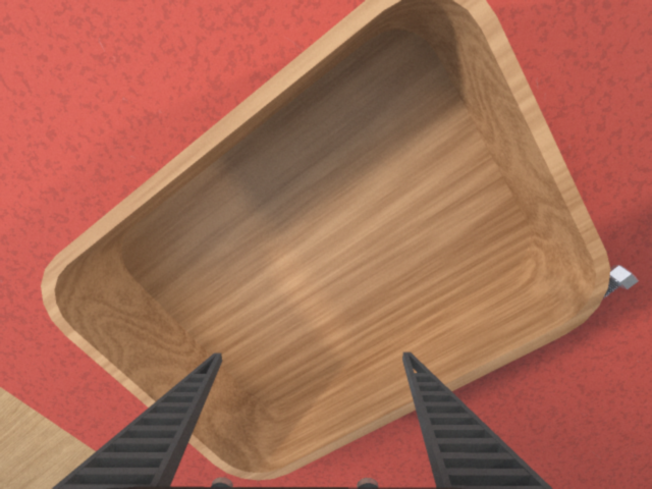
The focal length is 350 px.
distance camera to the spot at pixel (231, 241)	256 millimeters
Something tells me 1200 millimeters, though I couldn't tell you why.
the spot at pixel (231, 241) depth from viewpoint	256 millimeters
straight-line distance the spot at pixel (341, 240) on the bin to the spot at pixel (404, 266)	52 millimeters
